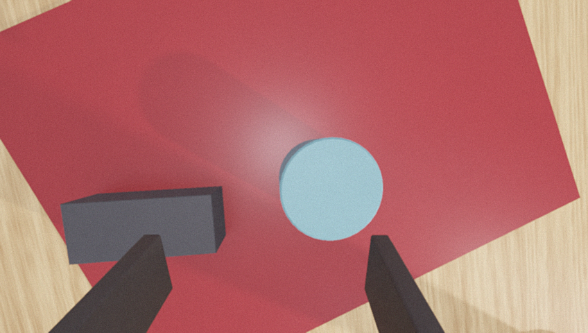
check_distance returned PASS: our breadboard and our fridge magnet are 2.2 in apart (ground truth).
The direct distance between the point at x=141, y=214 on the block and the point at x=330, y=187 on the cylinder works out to 4.8 in.
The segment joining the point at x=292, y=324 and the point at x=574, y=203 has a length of 10.8 in.
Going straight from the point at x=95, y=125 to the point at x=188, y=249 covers 4.6 in.
